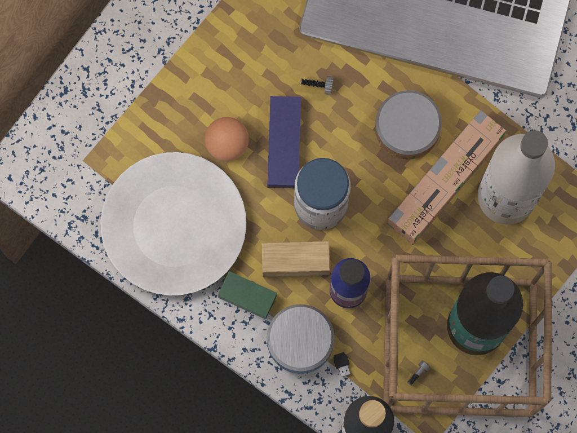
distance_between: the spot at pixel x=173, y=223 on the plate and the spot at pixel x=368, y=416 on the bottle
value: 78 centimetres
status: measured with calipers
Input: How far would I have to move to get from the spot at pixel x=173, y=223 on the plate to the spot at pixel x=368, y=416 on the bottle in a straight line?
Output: That's given as 78 centimetres.
